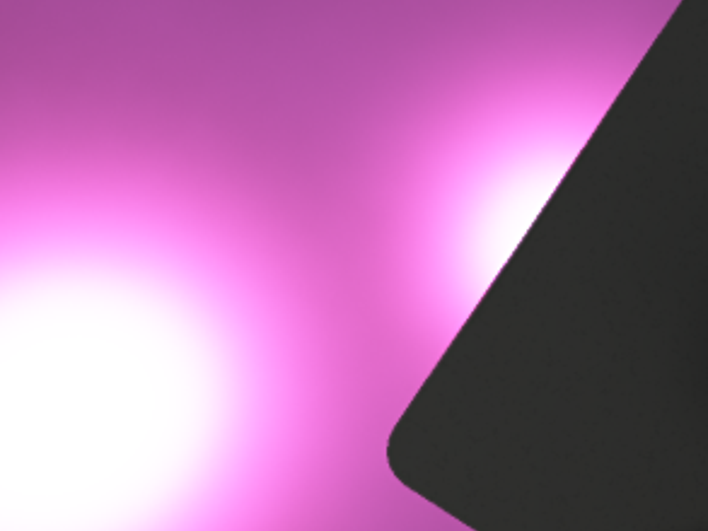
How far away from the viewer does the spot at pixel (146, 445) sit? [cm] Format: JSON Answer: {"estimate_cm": 20.7}
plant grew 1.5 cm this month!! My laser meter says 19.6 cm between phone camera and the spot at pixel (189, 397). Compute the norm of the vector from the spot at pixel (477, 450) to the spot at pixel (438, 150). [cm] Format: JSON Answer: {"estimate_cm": 6.7}
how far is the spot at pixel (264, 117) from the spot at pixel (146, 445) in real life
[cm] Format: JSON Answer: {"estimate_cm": 7.6}
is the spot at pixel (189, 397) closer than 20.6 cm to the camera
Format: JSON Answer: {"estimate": true}
